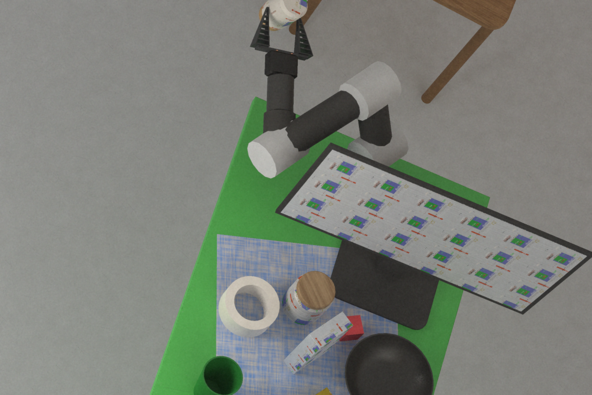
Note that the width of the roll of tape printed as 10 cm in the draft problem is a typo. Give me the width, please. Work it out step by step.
Depth ≈ 457.6 cm
Edge pixels: (227, 288), (270, 325)
Span in pixels = √((270 − 227)² + (325 − 288)²) = 57 px
Focal length ≈ 2310 px
Real span = depth × span in pixels / focal length = 457.6 × 57 / 2310 = 11.3 cm
